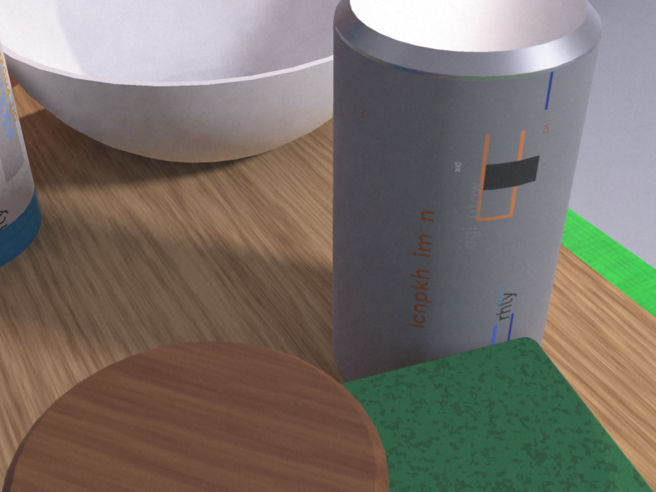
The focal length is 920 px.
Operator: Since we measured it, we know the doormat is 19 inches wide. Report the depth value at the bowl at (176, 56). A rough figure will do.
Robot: About 18 inches
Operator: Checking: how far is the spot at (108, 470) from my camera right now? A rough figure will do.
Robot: About 5 inches
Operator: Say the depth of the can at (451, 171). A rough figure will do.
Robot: About 9 inches
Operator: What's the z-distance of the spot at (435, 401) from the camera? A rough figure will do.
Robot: About 9 inches
